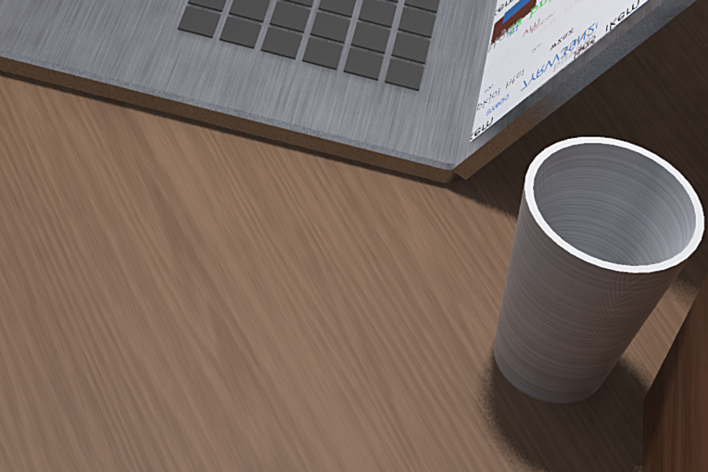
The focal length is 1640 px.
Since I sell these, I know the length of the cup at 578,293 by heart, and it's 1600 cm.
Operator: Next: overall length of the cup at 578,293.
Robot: Roughly 10.5 cm. The 1600 cm figure must have the wrong number or unit.
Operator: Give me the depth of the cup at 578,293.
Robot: roughly 59.1 cm
